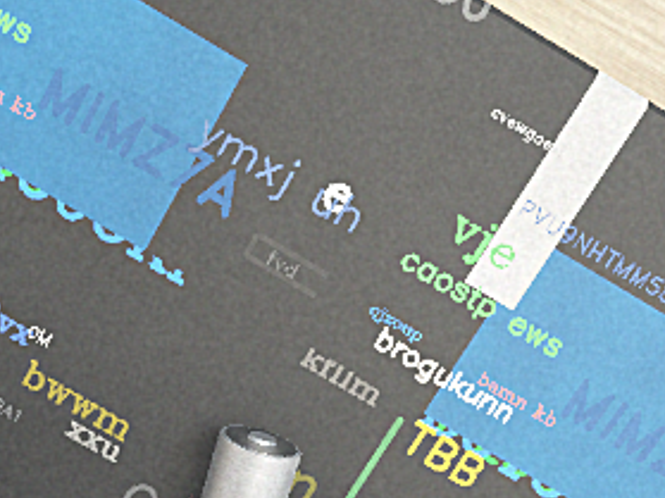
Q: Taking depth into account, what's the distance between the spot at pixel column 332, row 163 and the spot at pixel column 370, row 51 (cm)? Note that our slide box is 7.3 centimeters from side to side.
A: About 2.7 centimetres.
